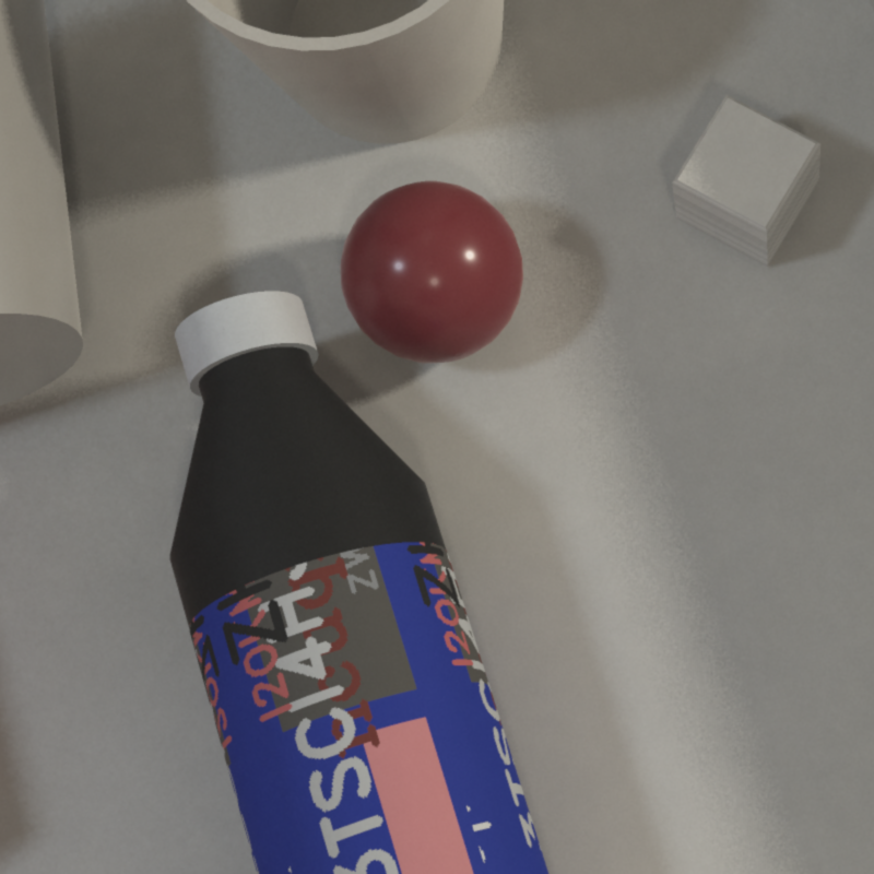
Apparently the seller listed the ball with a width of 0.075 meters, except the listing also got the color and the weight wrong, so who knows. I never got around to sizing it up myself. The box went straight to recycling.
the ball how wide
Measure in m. 0.041
